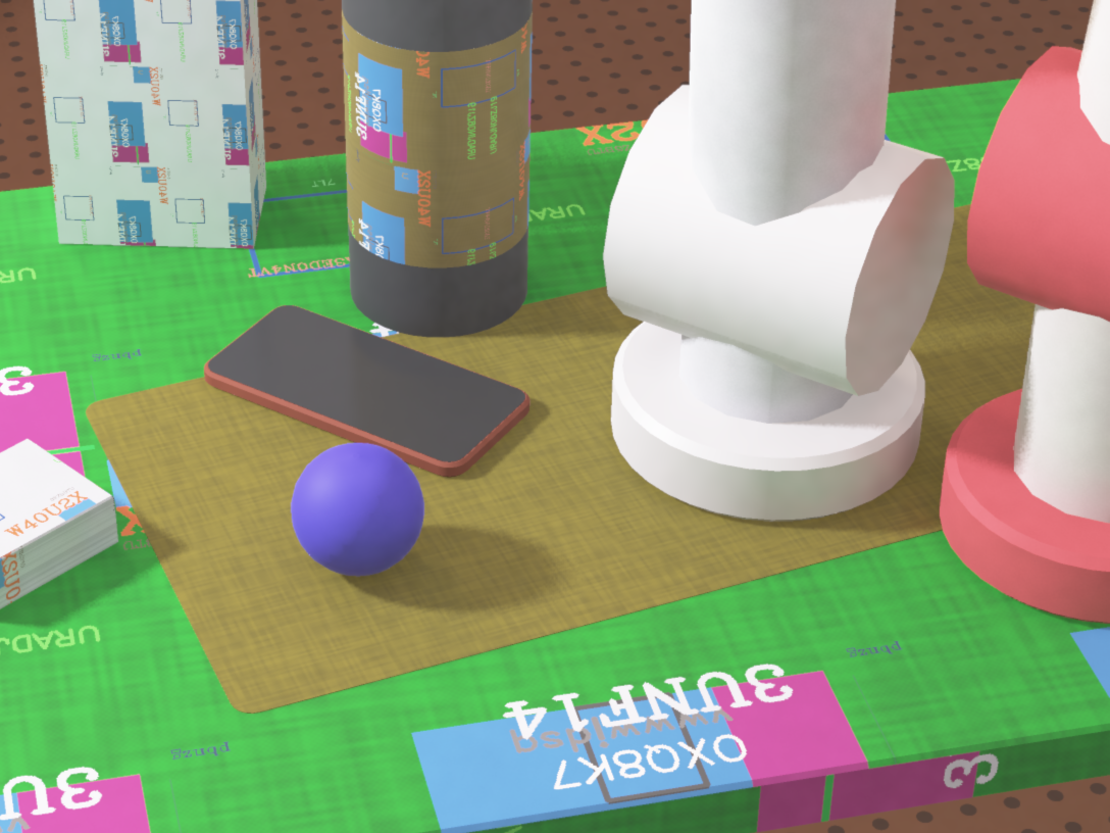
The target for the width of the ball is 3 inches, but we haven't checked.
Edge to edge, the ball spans 2 inches.
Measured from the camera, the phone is 50 inches away.
